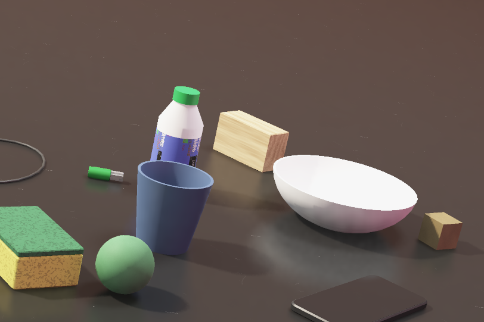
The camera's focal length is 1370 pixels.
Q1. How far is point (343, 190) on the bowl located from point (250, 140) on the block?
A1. I'd say 0.15 m.

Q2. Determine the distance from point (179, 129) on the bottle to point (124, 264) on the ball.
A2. I'd say 0.32 m.

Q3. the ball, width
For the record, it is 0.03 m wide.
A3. 0.03 m wide.

